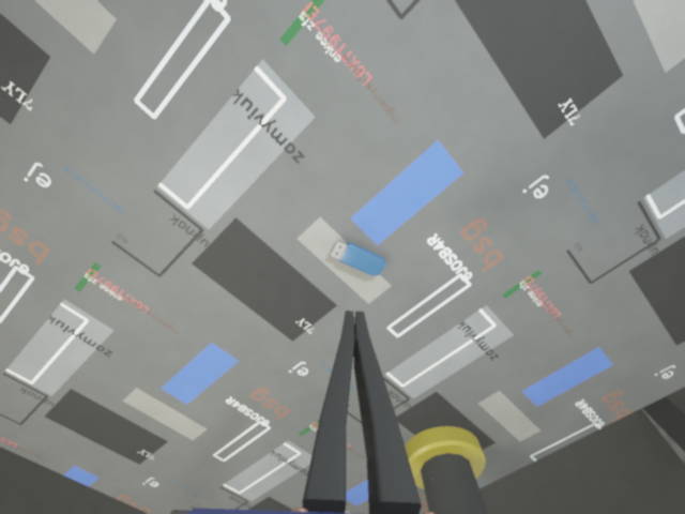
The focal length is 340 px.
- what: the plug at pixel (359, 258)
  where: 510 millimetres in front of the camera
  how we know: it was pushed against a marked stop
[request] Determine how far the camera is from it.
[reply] 510 millimetres
